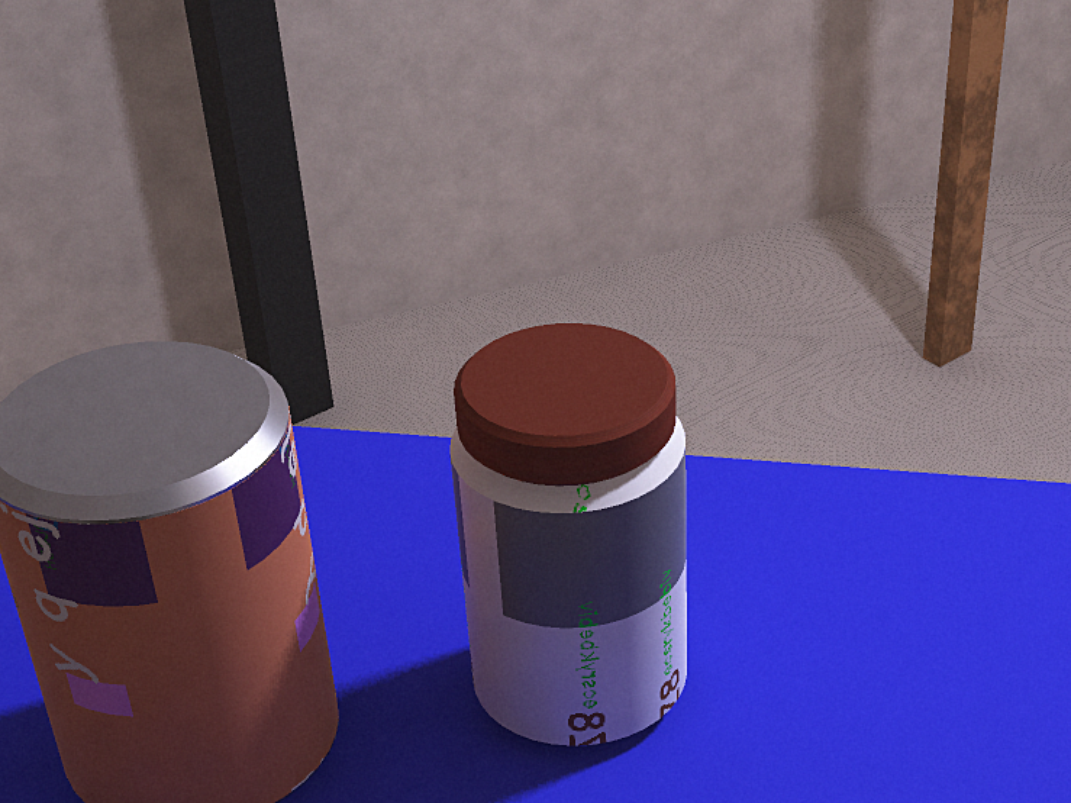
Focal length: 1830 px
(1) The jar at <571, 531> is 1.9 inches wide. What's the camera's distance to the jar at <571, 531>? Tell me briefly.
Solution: 14.6 inches.
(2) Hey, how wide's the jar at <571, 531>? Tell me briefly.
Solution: 1.9 inches wide.
